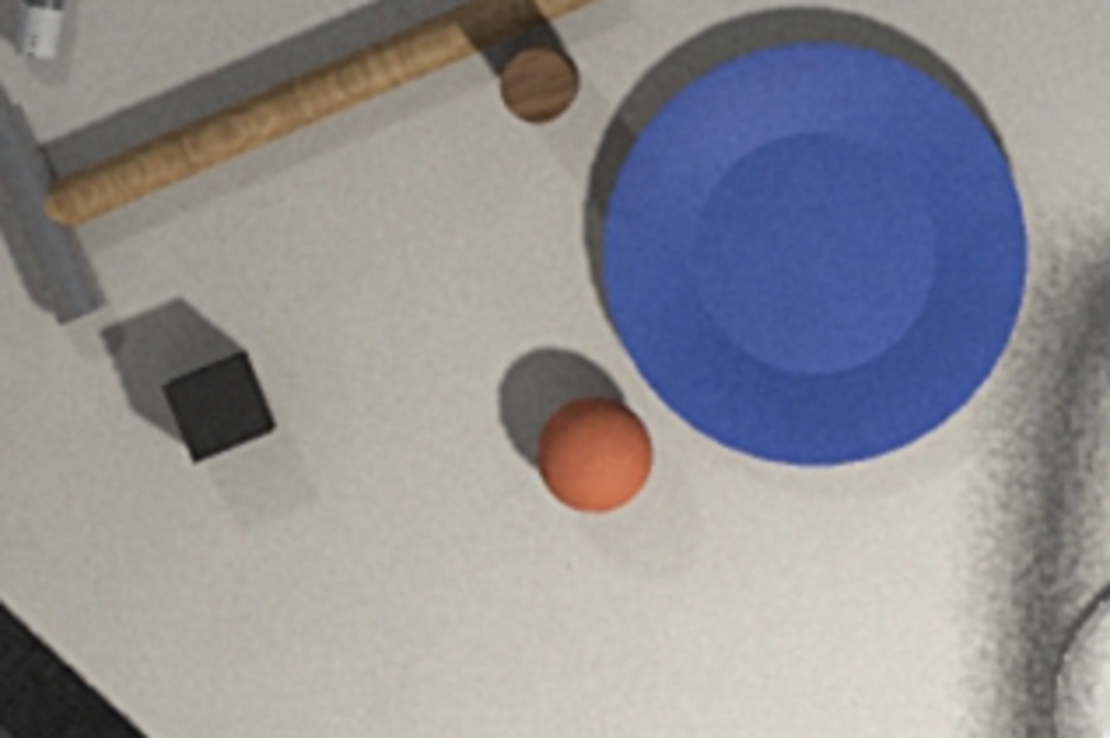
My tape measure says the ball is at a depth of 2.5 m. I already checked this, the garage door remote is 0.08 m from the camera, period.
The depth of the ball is 2.5 m.
